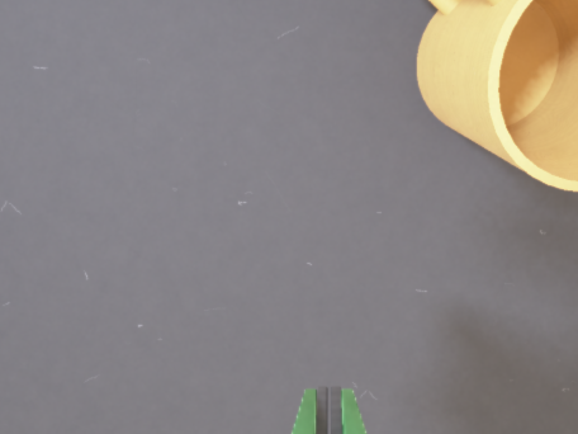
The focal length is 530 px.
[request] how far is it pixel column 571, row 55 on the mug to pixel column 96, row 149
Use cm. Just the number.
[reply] 22.4
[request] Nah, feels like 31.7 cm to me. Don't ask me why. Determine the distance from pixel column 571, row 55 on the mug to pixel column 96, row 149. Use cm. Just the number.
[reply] 22.4
